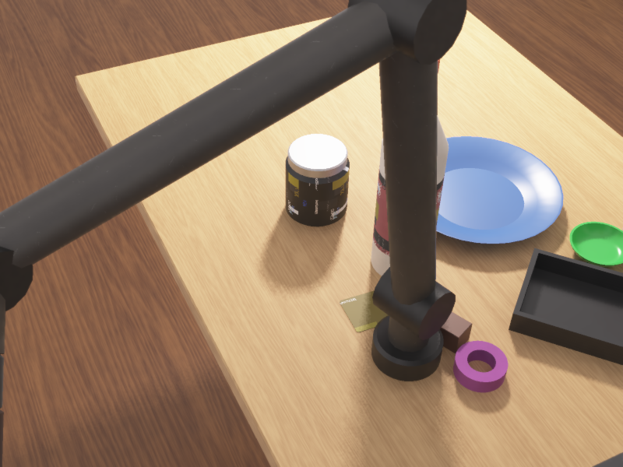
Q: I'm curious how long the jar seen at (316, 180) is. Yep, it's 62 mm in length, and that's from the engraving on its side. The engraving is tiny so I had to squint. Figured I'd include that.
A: 62 mm.
